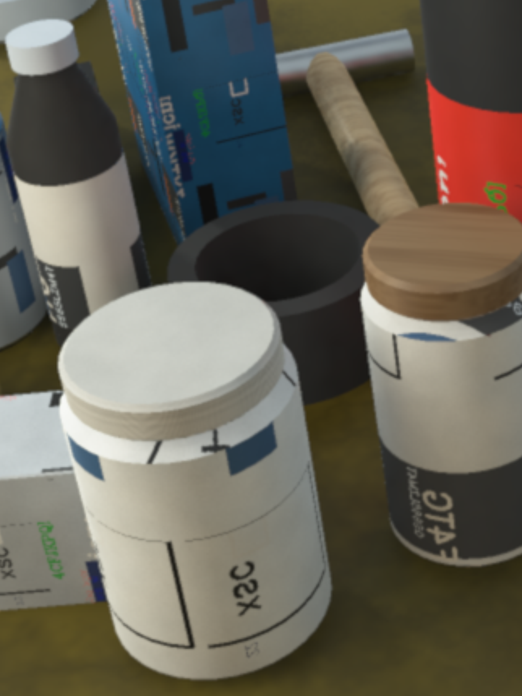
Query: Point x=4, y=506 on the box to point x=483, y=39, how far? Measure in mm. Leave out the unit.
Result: 244
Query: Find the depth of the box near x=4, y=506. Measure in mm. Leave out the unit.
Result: 592
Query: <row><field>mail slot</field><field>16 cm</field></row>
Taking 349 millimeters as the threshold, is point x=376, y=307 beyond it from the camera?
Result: yes
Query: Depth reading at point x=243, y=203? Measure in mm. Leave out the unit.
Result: 780
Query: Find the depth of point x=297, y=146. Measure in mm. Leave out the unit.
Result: 911
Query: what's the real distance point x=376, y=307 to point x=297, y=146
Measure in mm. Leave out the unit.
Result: 369
